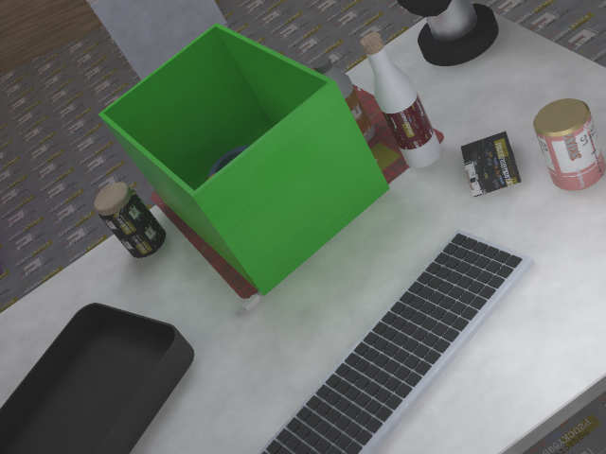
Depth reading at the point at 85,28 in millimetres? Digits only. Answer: 4024
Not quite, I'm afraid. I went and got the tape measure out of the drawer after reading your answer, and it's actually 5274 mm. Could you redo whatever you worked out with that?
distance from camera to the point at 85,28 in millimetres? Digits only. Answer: 5274
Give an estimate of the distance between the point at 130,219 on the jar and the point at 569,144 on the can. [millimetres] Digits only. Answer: 945
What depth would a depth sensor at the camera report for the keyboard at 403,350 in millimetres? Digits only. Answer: 1479
